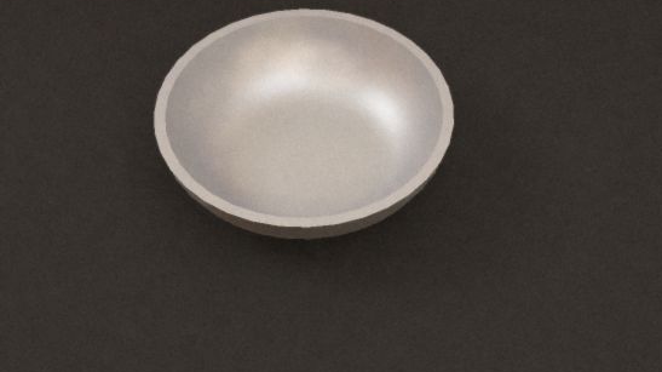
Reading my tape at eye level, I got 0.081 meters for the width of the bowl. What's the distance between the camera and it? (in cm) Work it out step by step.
Real size: about 8.1 cm, as given
Edges: (155, 124), (453, 124)
Apparent size = 453 - 155 = 298 px
Focal length: about 1160 px
Depth = focal length * real size / apparent size = 1160 * 8.1 / 298 = 31.5 cm
